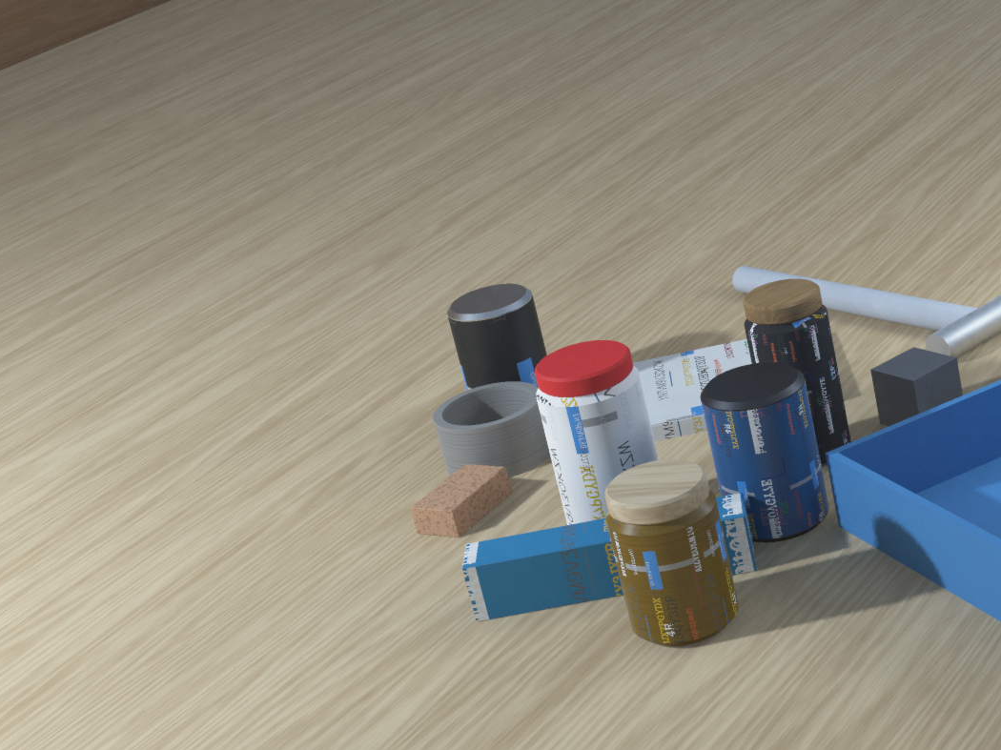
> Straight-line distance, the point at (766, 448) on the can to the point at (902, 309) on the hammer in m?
roughly 0.38 metres
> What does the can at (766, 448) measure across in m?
roughly 0.07 metres
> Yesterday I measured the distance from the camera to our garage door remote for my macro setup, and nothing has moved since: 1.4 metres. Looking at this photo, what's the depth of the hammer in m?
roughly 1.71 metres
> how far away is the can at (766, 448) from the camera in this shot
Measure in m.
roughly 1.37 metres
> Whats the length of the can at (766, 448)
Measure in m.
roughly 0.12 metres
